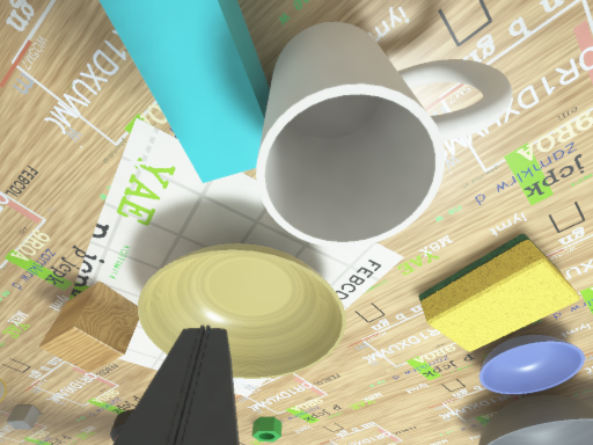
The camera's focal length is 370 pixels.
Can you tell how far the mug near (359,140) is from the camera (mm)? 208 mm
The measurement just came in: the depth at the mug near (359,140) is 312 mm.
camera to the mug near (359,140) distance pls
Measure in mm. 312 mm
